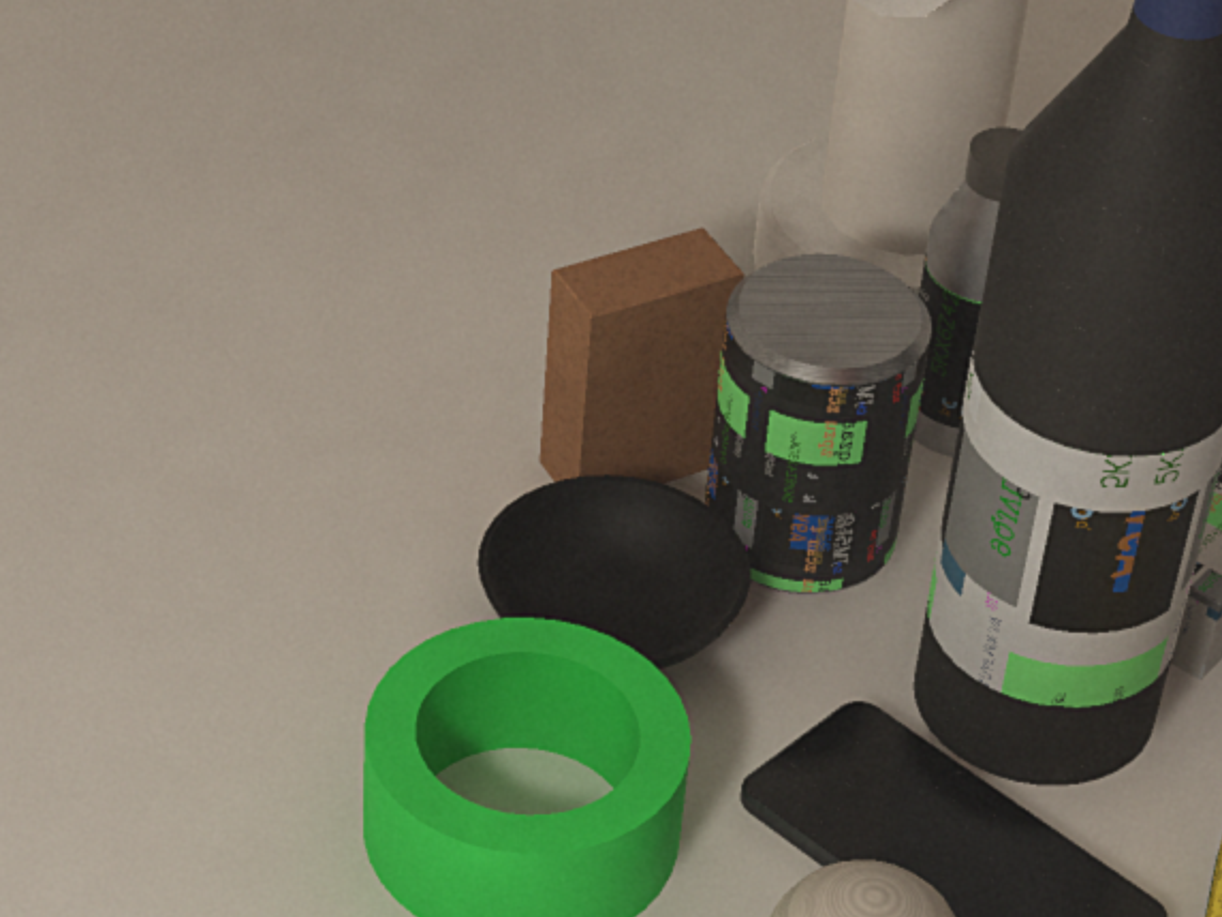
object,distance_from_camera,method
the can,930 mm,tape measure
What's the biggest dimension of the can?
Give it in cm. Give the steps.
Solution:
Distance from the camera ≈ 93.0 cm, as given
Opposite edges: (783, 591), (839, 256)
Span in pixels = √((839 - 783)² + (591 - 256)²) = 340 px
Focal length ≈ 3210 px
Real span = distance from the camera × span in pixels / focal length = 93.0 × 340 / 3210 = 9.9 cm
